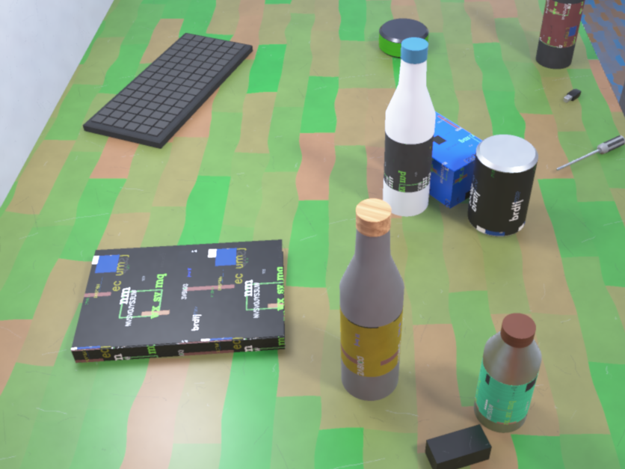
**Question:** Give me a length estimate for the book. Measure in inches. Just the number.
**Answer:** 8.8

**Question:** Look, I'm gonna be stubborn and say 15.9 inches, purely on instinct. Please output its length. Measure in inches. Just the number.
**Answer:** 8.8

